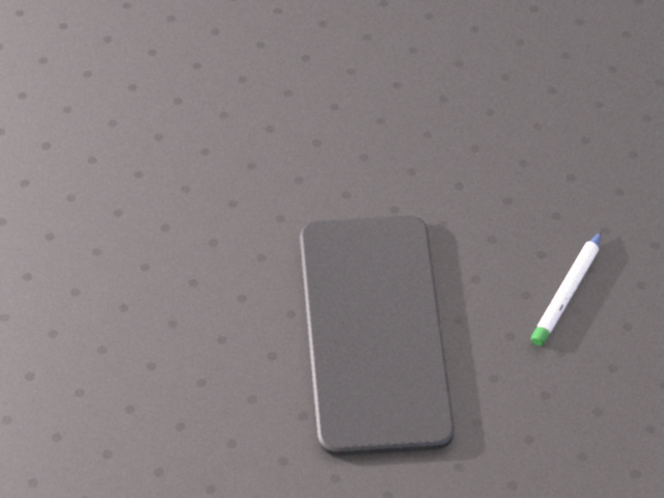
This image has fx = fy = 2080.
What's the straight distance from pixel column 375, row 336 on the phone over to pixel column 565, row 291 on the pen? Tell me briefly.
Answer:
Roughly 11.7 cm in a straight line.
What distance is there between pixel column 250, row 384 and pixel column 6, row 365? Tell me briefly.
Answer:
Around 14 cm, point to point.
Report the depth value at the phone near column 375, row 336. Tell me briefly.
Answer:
Somewhere near 119.6 cm.
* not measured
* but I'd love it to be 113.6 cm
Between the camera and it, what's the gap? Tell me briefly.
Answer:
Maybe 119.6 cm.
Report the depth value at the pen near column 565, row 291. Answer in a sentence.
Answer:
Its depth is about 121.6 cm.
